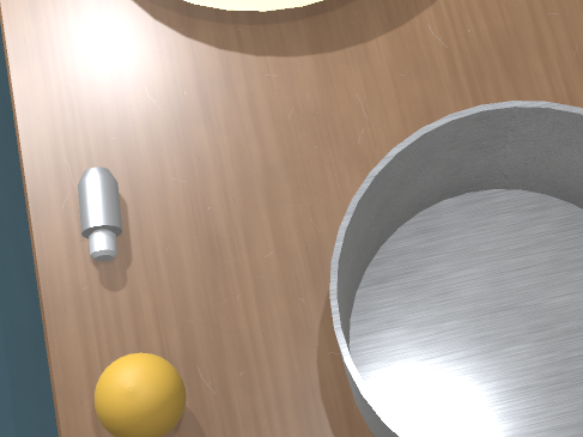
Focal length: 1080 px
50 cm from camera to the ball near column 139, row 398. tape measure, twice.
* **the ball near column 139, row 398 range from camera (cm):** 50
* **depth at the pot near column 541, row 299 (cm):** 54
